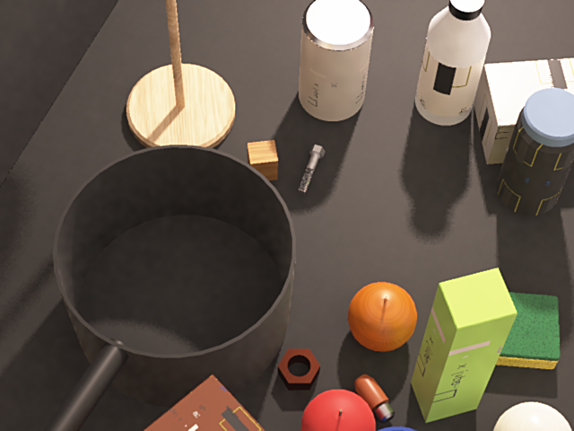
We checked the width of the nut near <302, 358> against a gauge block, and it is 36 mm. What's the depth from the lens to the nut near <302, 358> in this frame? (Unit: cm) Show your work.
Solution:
True size = 3.6 cm (your figure)
Edge pixels: (278, 369), (319, 369)
Size in pixels = 319 - 278 = 41 px
Focal length ≈ 1210 px
Depth = focal length * true size / size in pixels = 1210 * 3.6 / 41 = 106.2 cm
